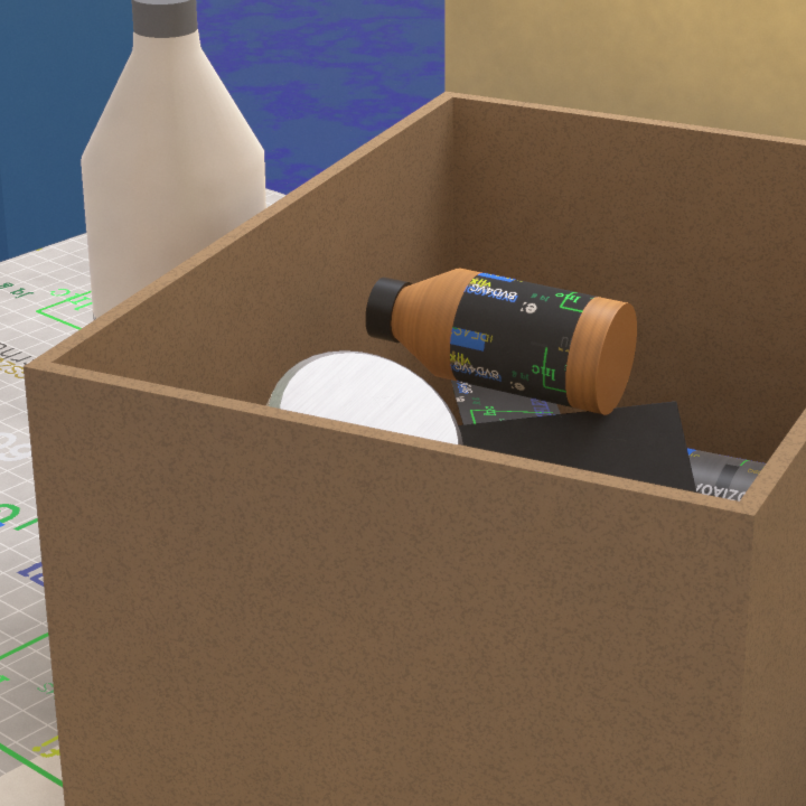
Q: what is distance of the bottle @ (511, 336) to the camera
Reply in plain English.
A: 99.5 centimeters or so.
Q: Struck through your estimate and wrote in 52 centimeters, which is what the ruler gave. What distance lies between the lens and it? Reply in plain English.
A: It's 52 centimeters away.
